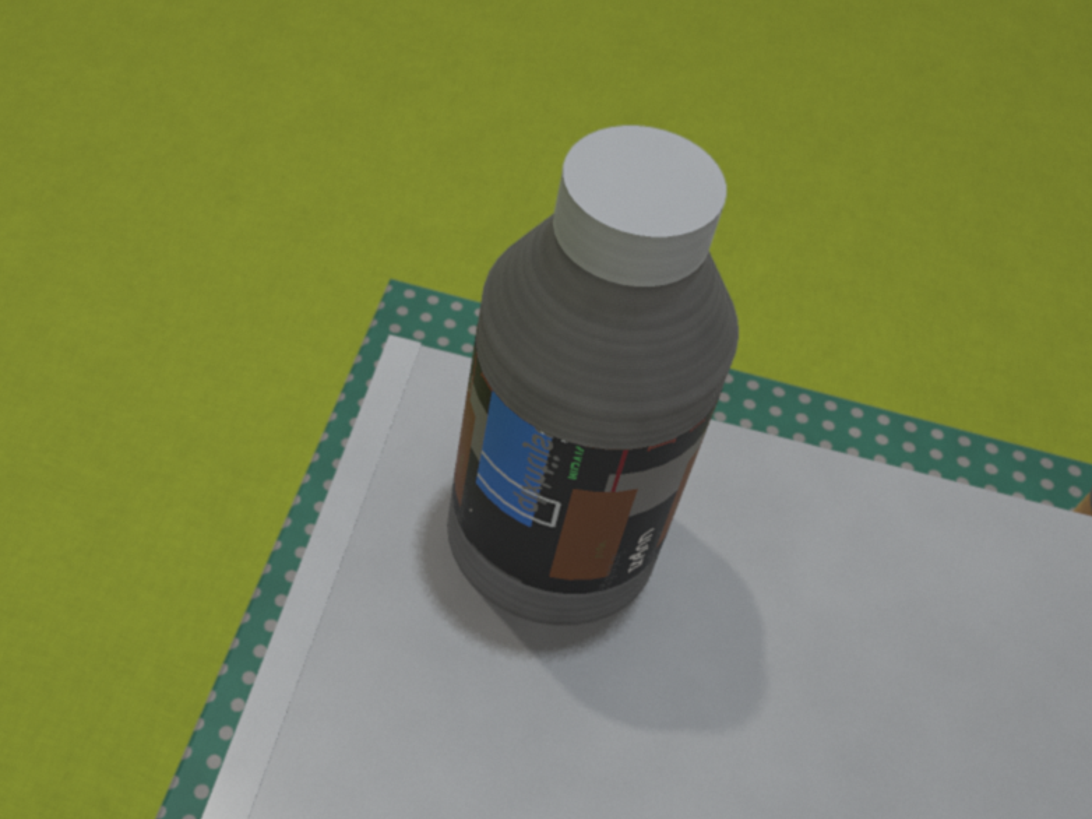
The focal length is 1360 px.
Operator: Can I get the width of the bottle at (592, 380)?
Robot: 5 cm
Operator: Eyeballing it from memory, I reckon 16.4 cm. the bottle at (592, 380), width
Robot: 5 cm
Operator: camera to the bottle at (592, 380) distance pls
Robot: 25.9 cm
